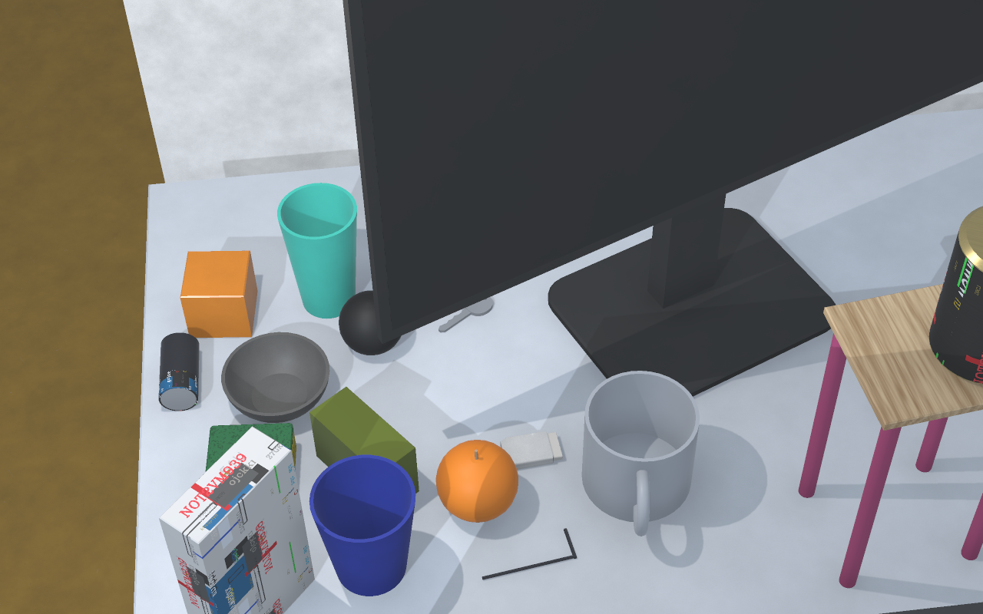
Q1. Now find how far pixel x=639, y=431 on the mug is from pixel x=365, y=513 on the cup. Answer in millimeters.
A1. My estimate is 244 millimeters.

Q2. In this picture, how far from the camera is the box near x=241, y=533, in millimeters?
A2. 1118 millimeters.

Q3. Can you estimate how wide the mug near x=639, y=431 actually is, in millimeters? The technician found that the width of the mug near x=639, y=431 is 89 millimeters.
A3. 89 millimeters, as you mentioned.

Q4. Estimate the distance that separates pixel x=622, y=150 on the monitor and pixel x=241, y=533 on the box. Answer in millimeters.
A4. It comes to 413 millimeters.

